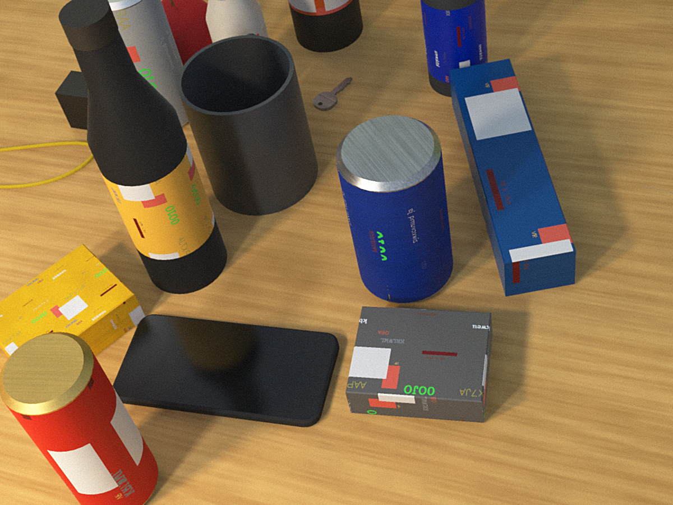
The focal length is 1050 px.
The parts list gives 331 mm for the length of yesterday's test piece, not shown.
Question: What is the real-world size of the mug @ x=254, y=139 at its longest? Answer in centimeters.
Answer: It's about 13.4cm long.

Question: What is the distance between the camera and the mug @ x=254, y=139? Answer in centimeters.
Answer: About 73.6cm.

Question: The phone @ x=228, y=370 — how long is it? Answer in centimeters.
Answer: 14.6cm or so.

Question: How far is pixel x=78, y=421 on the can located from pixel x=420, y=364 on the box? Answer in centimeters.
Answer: About 21.5cm.

